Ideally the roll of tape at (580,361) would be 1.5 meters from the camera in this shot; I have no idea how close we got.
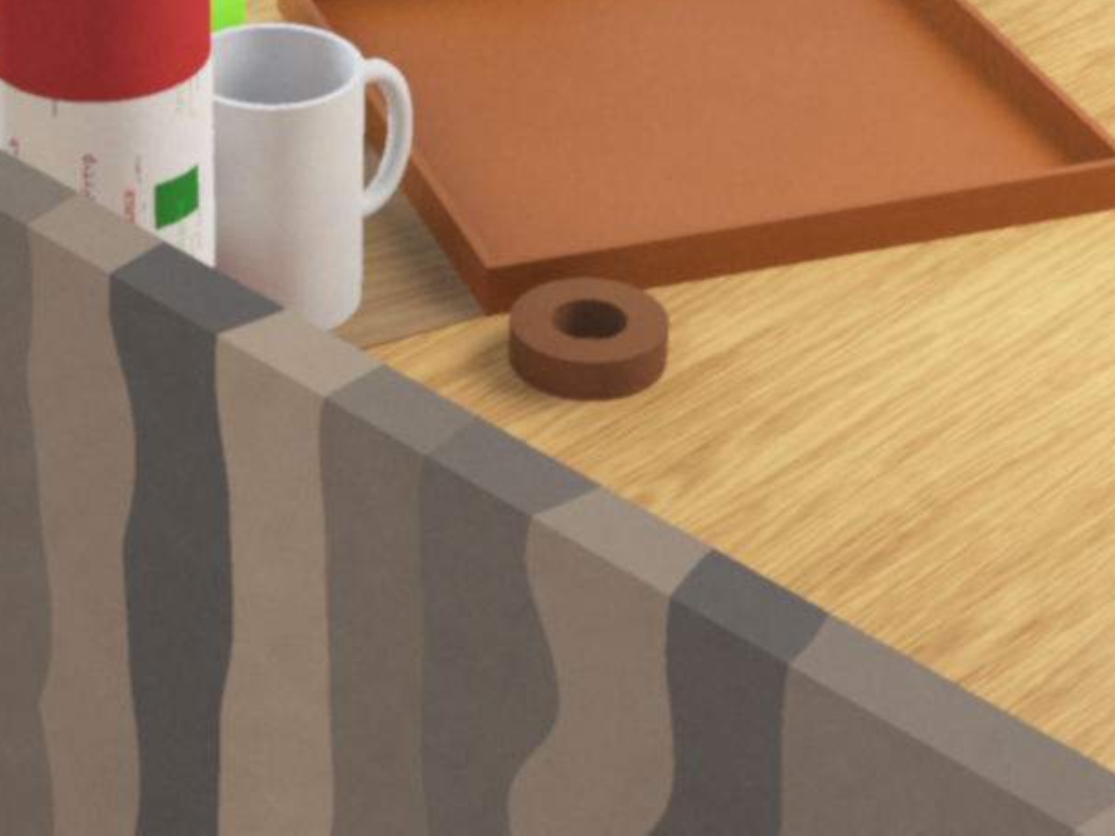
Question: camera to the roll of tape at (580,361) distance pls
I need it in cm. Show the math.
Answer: Actual size: about 6.5 cm
Opposite edges: (509, 340), (667, 340)
Size in pixels = 667 - 509 = 158 px
Focal length: about 3470 px
Depth = focal length * actual size / size in pixels = 3470 * 6.5 / 158 = 142.8 cm
